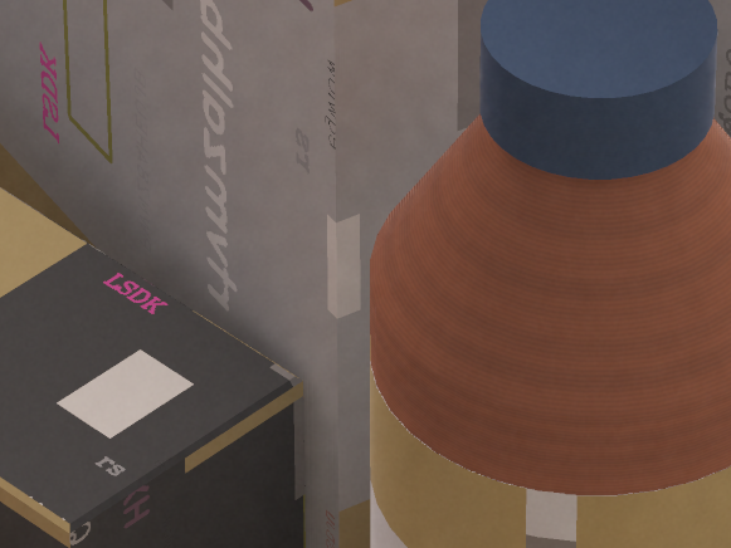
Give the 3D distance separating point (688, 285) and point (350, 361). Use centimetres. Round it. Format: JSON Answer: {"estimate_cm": 9}
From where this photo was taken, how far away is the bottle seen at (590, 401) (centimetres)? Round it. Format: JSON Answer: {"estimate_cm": 84}
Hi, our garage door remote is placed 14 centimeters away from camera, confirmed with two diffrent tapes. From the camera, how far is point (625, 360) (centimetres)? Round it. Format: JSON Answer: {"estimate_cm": 84}
